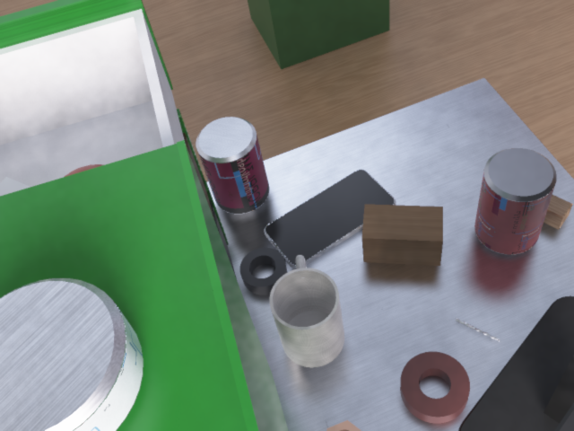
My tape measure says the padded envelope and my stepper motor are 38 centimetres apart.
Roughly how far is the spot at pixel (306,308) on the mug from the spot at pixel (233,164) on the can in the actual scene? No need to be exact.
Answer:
19 centimetres
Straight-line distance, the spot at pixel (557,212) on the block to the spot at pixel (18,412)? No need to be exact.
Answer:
65 centimetres
